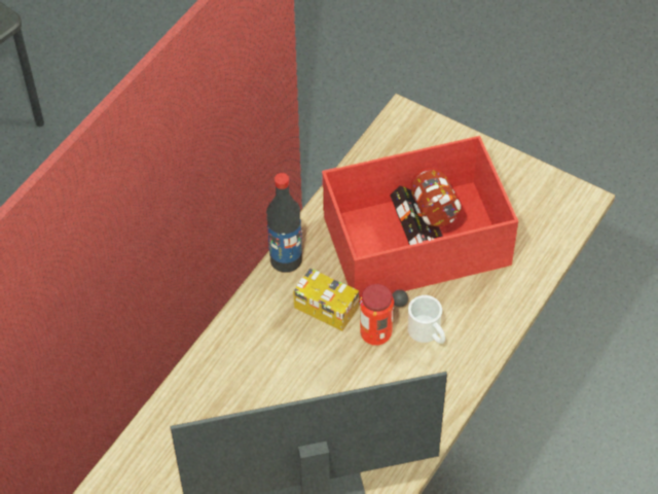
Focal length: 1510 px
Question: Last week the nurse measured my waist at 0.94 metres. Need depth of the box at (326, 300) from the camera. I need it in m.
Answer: 3.36 metres

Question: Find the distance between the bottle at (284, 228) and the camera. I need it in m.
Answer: 3.35 metres

